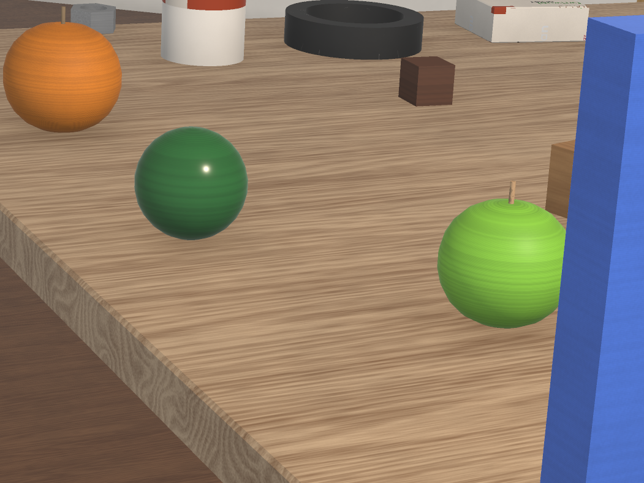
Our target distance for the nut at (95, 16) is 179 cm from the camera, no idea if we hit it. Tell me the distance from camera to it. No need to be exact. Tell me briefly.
I'd say 136 cm.

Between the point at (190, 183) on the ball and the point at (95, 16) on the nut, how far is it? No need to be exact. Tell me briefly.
Around 51 cm, point to point.

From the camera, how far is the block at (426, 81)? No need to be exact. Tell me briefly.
The depth is 120 cm.

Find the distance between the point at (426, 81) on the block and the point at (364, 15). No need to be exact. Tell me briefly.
Just about 22 cm.

